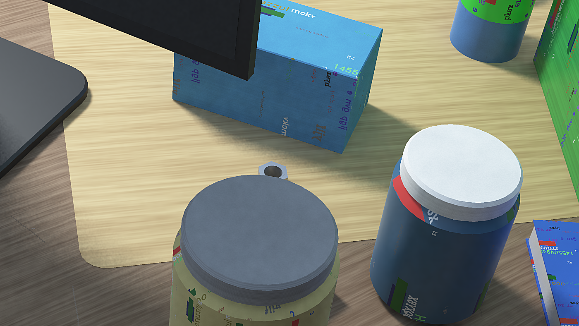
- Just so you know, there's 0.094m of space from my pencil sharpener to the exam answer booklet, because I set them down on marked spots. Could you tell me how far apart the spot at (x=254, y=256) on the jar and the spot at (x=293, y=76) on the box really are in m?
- The straight-line distance between the spot at (x=254, y=256) on the jar and the spot at (x=293, y=76) on the box is 0.254m.
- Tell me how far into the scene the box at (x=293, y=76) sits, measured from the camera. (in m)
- The box at (x=293, y=76) is at a depth of 0.702m.
